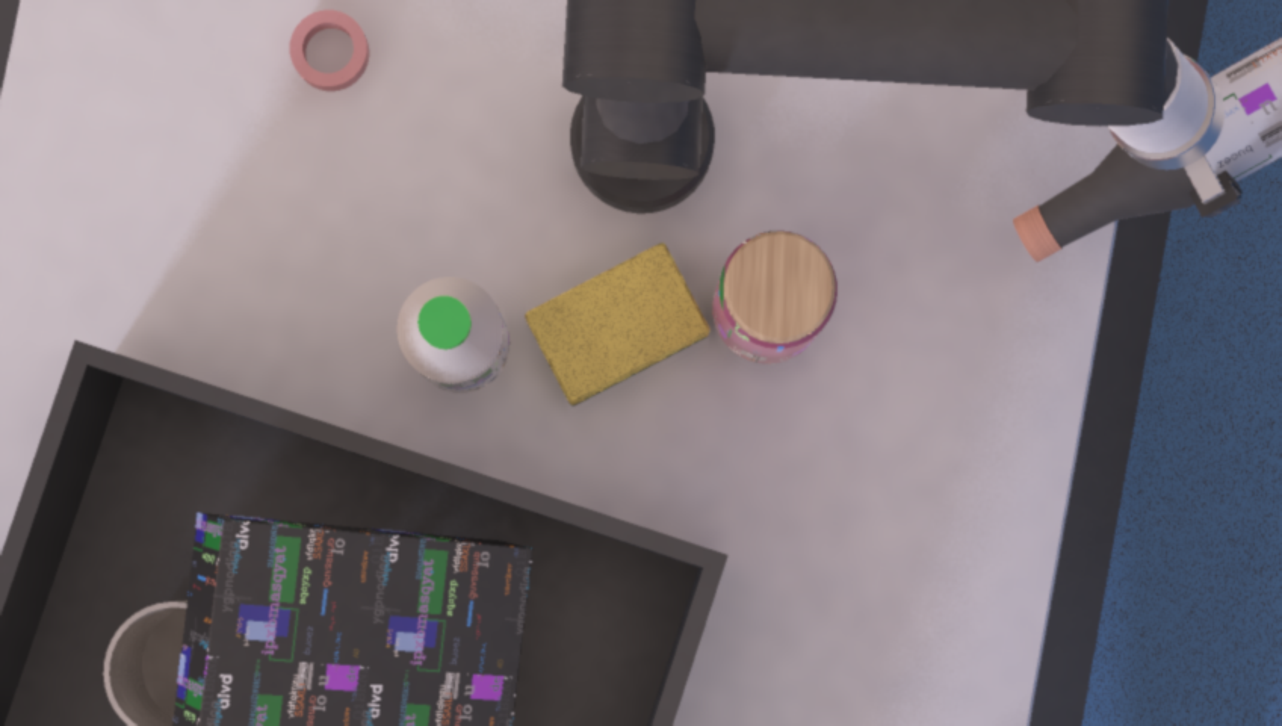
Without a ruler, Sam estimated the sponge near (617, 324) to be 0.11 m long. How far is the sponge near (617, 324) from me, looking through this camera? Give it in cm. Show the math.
True span: about 9.7 cm
Edges: (548, 360), (687, 287)
Span in the image = sqrt((687 - 548)^2 + (360 - 287)^2) = 157 px
Focal length: about 2760 px
Depth = focal length * true span / span in the image = 2760 * 9.7 / 157 = 170.5 cm
